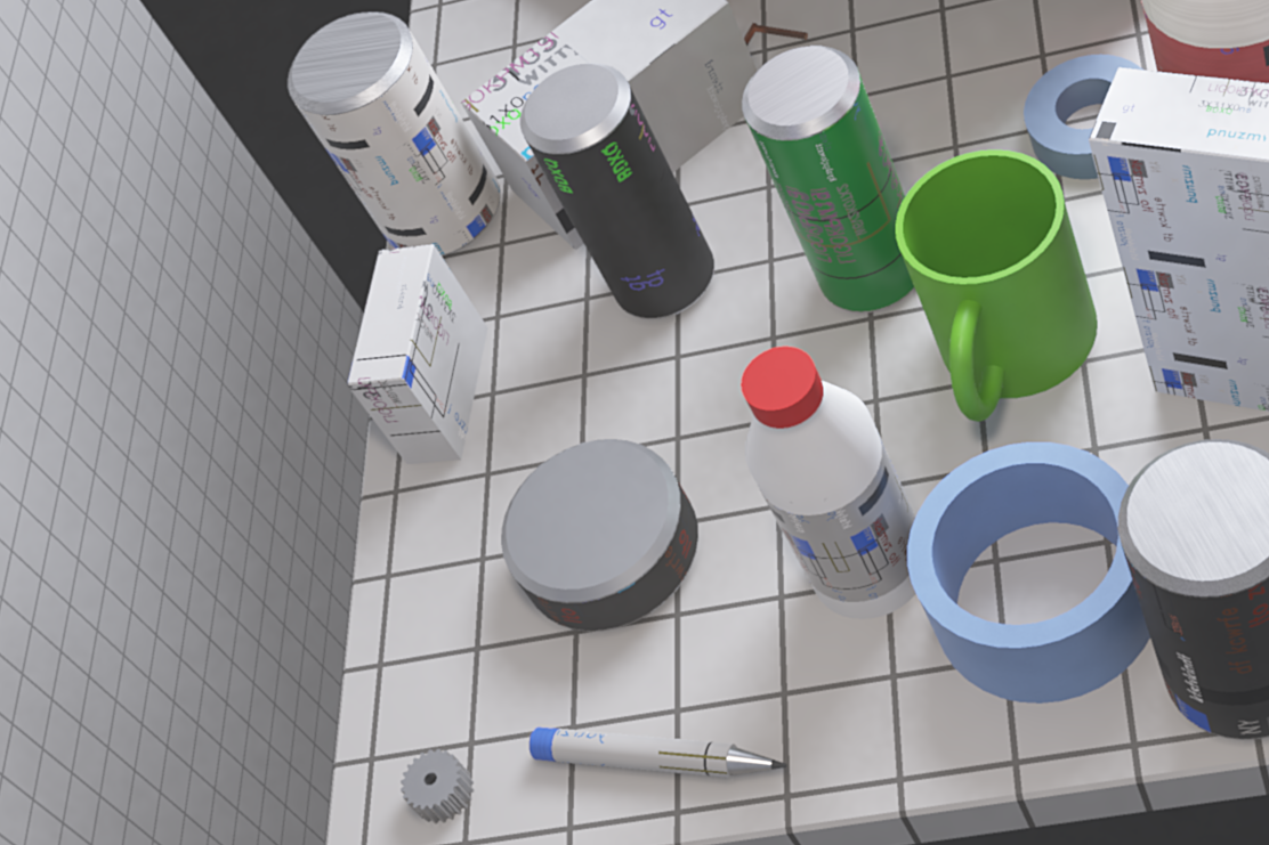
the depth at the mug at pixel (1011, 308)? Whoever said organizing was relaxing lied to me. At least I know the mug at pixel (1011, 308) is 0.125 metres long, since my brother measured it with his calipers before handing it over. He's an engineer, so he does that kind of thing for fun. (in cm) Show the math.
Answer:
Physical size ≈ 12.5 cm (from the question)
Edge pixels: (957, 156), (1044, 392)
Apparent size = √((1044 - 957)² + (392 - 156)²) = 252 px
Focal length ≈ 2230 px
Depth = focal length · physical size / apparent size = 2230 · 12.5 / 252 = 110.6 cm
